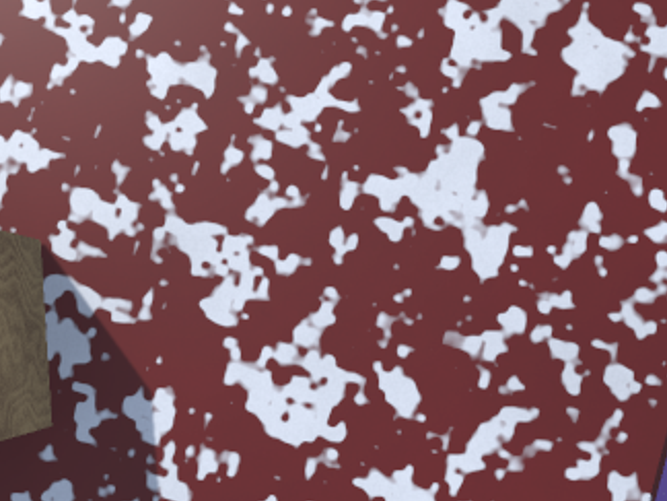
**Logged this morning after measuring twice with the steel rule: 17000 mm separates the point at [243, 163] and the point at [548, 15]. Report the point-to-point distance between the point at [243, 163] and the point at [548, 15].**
About 85 mm, going by the photo. Is 17000 mm a typo?

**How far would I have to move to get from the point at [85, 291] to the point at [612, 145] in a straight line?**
137 mm

